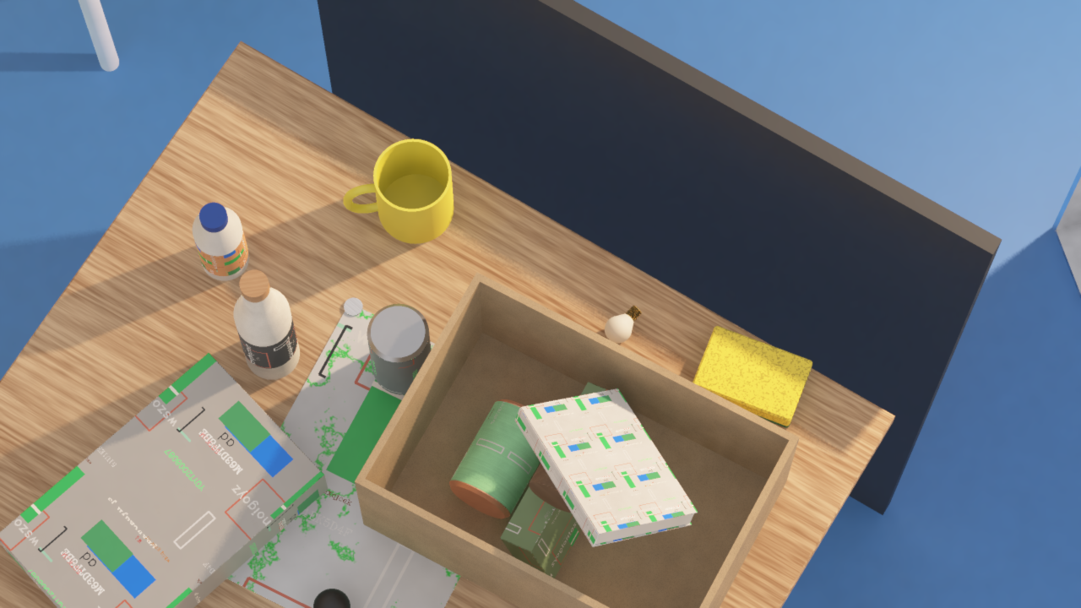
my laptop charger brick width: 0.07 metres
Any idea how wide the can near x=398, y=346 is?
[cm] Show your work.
Distance from the camera ≈ 314.8 cm
Endpoints: (370, 353), (430, 344)
Size in pixels = √((430 − 370)² + (353 − 344)²) = 61 px
Focal length ≈ 2970 px
Real size = distance from the camera × size in pixels / focal length = 314.8 × 61 / 2970 = 6.5 cm
